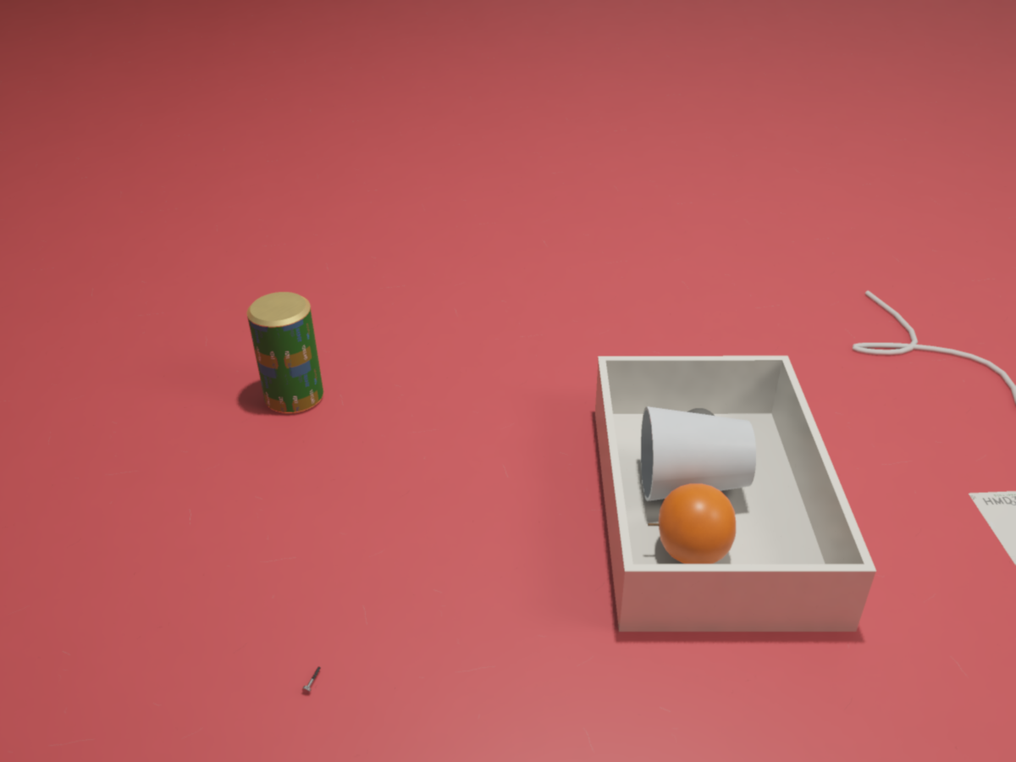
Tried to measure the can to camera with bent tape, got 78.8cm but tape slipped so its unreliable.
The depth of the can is 97.8cm.
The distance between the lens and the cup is 85.8cm.
